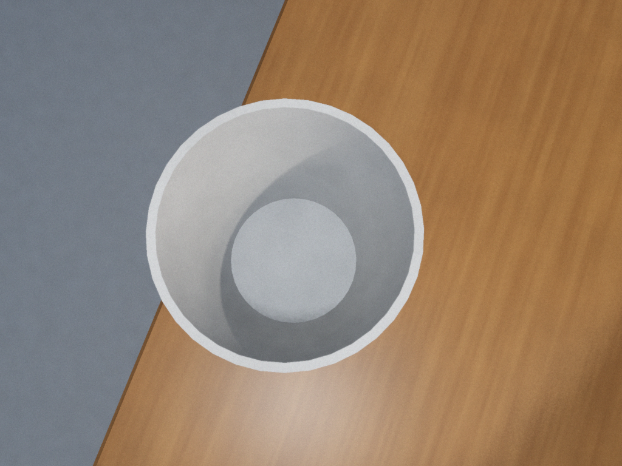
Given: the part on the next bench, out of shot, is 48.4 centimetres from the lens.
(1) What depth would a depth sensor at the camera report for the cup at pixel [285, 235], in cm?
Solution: 26.8
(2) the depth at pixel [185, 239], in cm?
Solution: 21.4
